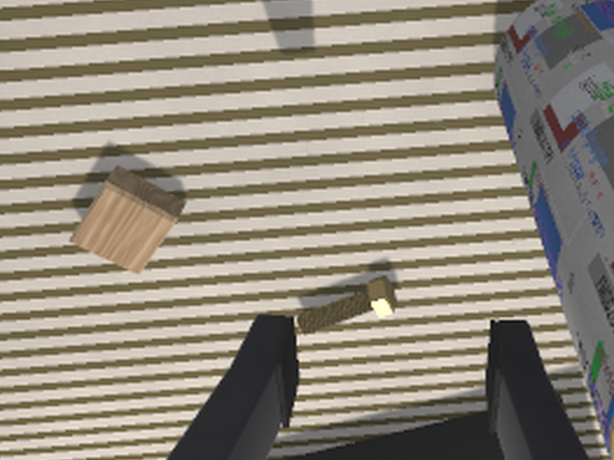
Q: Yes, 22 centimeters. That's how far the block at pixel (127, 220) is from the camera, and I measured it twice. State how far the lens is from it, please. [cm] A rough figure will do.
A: 22
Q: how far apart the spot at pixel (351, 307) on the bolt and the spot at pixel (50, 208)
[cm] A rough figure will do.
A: 10
